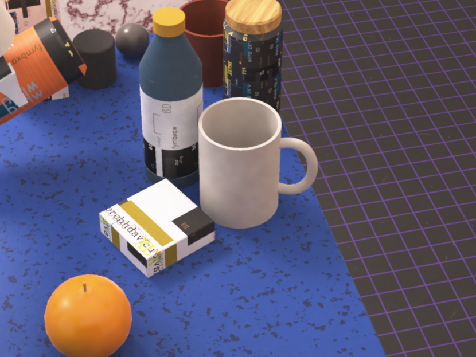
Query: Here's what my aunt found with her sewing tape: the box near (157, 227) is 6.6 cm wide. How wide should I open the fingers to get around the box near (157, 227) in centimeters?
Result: 6.6
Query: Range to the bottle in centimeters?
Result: 86
